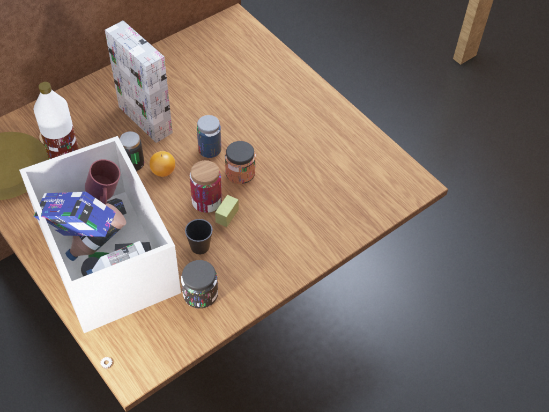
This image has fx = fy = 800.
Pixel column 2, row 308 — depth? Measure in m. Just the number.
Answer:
2.73
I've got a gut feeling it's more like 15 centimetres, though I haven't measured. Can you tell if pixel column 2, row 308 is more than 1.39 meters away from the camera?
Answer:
Yes
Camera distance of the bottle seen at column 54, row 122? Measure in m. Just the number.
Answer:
2.1
